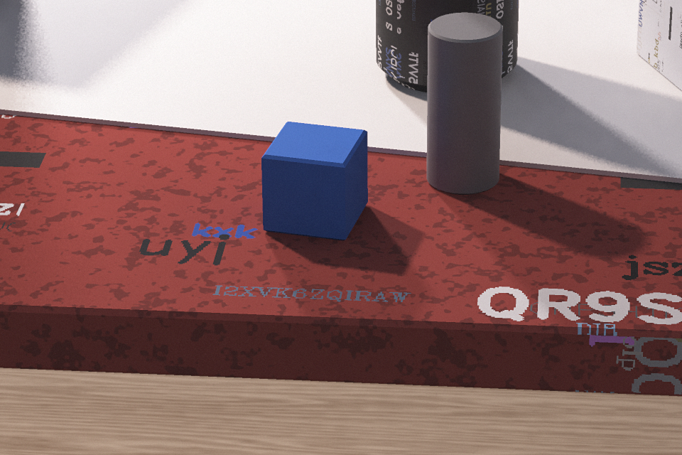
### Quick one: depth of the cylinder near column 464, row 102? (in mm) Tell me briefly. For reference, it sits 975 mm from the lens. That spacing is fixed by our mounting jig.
Based on your figure, 975 mm.

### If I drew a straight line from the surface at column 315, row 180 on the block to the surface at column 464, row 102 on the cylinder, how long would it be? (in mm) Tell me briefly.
Straight line: 72 mm.

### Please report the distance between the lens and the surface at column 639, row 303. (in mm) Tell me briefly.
914 mm.

